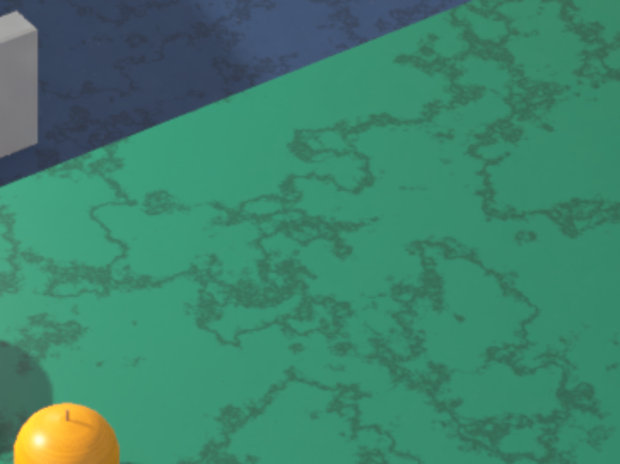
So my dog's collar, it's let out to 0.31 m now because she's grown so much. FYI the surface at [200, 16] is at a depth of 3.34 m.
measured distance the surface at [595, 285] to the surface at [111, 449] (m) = 0.39
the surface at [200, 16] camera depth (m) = 3.34
